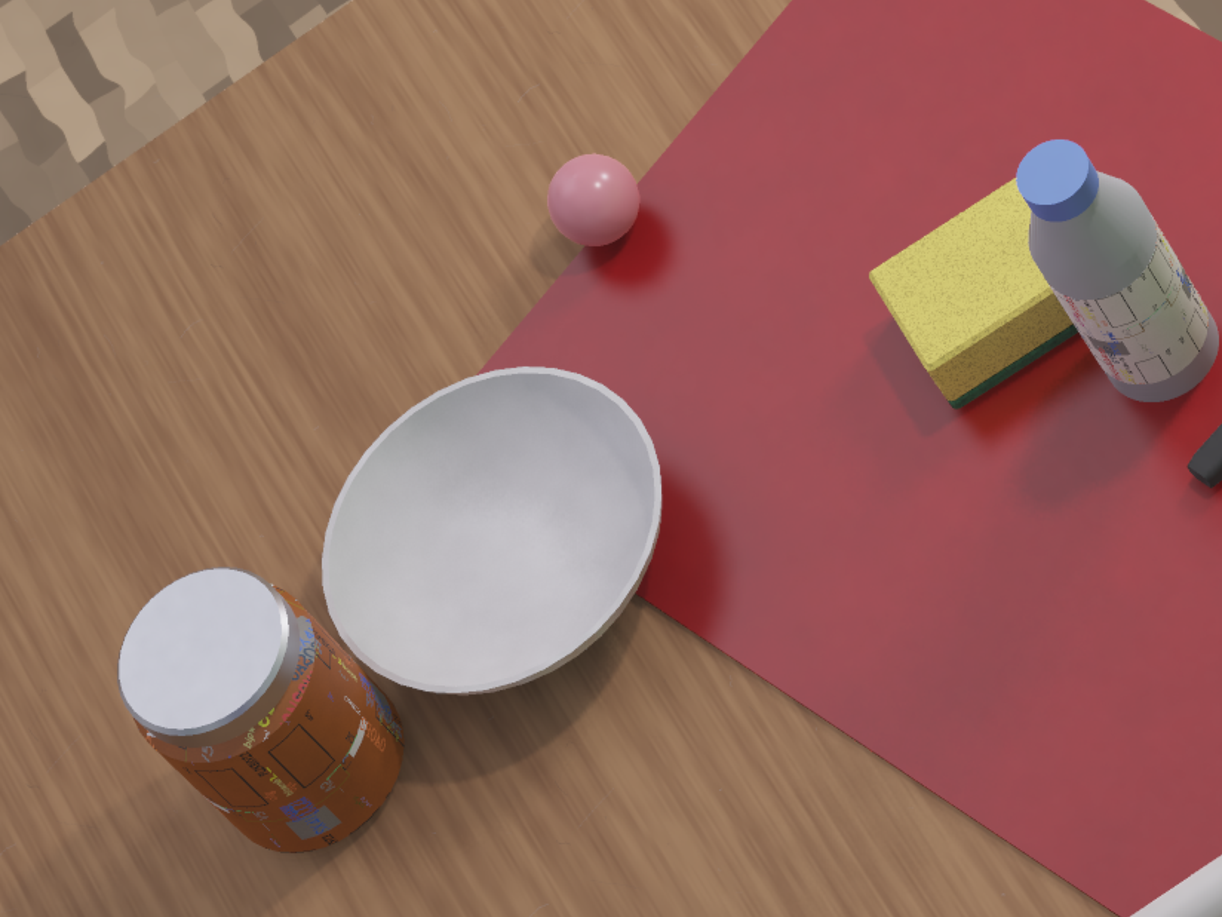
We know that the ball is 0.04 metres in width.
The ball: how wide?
0.04 metres
